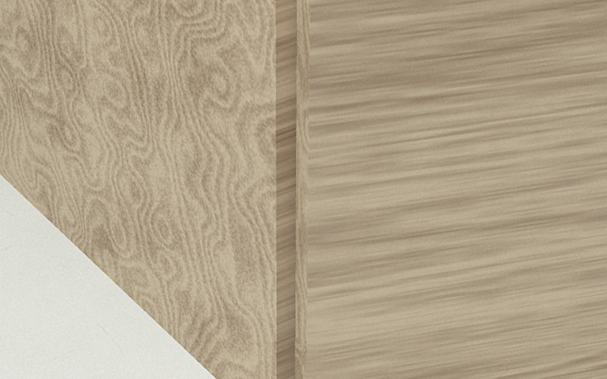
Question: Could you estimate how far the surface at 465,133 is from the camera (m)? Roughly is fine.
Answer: 0.45

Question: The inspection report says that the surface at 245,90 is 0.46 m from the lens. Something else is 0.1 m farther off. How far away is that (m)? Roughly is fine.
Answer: 0.56

